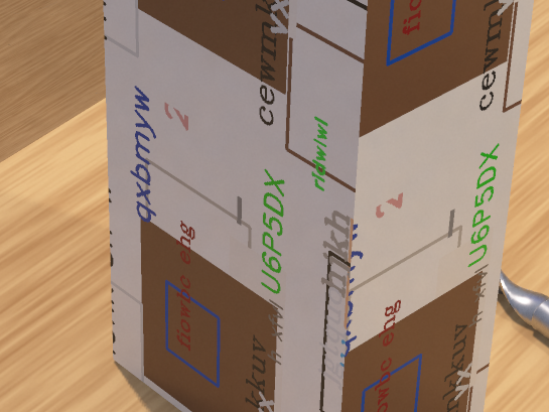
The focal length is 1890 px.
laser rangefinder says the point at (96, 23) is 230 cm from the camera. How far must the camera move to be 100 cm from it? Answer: That comes to 130 cm.
